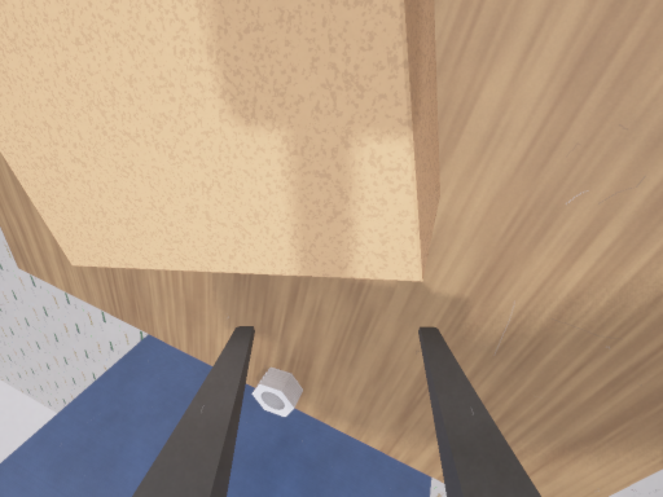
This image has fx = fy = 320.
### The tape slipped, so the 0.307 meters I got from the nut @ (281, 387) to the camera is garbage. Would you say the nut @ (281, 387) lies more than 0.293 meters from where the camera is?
no

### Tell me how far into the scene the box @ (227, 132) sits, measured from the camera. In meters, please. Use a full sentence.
Seen from the camera, the box @ (227, 132) lies at a depth of 0.087 meters.

